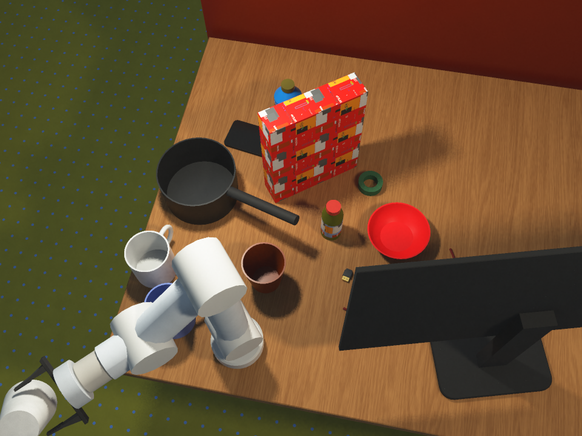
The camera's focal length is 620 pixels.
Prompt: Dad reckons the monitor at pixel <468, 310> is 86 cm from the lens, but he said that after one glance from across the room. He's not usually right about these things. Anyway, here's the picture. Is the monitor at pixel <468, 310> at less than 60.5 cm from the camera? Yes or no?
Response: no

